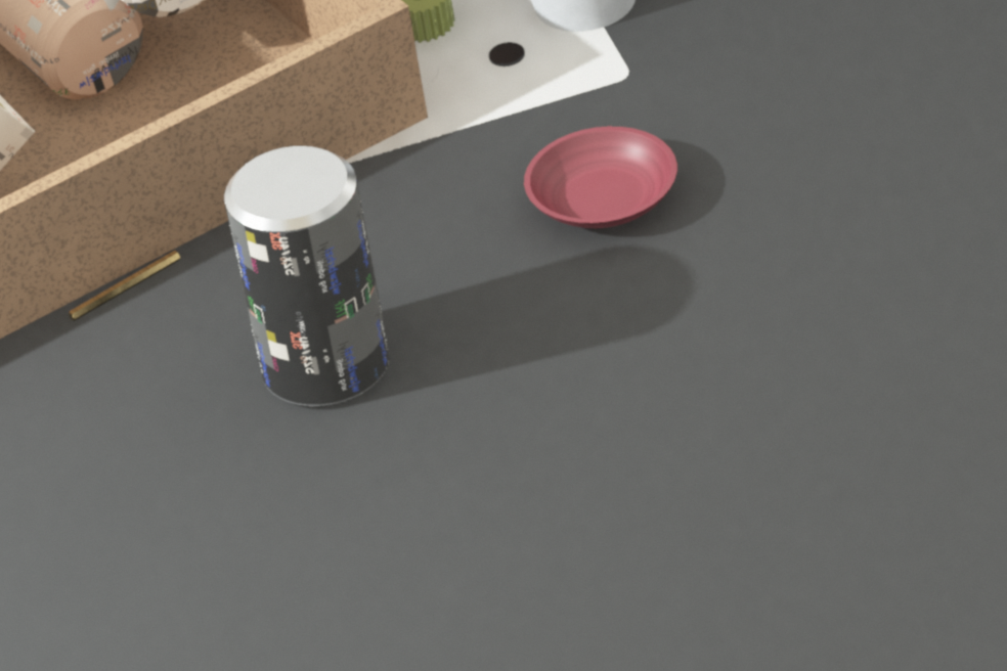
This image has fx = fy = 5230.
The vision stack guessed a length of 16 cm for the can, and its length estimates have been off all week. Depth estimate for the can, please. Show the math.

Physical span ≈ 13.4 cm
Edge pixels: (282, 149), (333, 404)
Span in pixels = sqrt((333 - 282)^2 + (404 - 149)^2) = 260 px
Depth = focal length * physical span / span in pixels = 5230 * 13.4 / 260 = 269.5 cm
